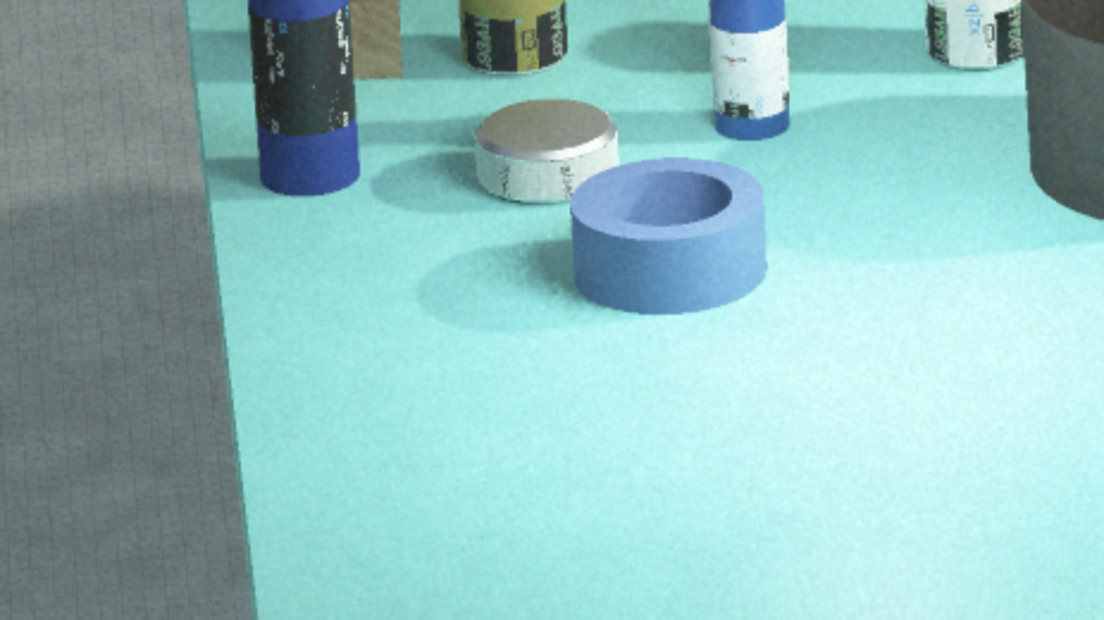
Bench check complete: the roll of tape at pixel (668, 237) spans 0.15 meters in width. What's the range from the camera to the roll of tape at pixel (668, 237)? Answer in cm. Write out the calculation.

Physical size = 15.0 cm (from the question)
Edge pixels: (573, 236), (764, 236)
Size in the image = 764 - 573 = 191 px
Focal length ~ 7650 px
Distance from the camera = focal length * physical size / size in the image = 7650 * 15.0 / 191 = 600.8 cm
